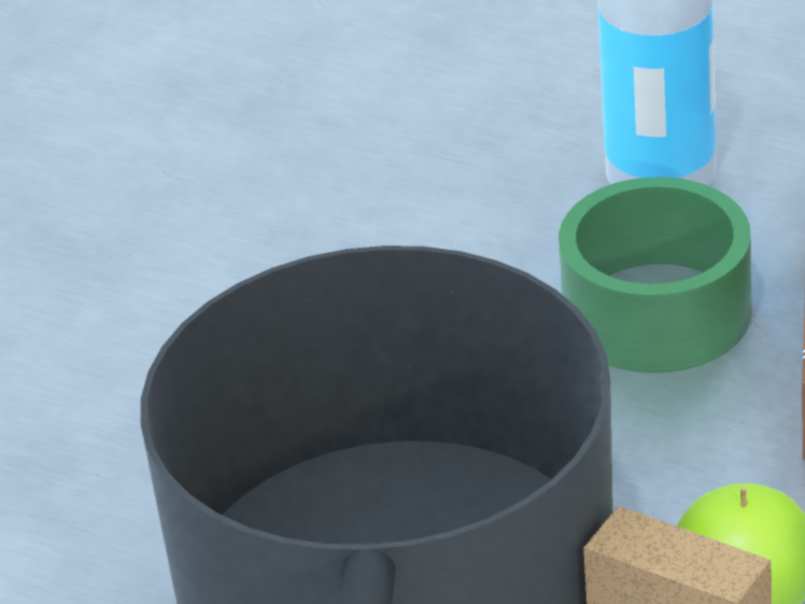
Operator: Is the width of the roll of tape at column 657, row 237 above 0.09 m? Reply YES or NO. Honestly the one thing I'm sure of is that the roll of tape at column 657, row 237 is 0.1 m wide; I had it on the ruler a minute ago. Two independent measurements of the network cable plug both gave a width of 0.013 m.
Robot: YES
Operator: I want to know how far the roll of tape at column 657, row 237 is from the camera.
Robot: 1.91 m
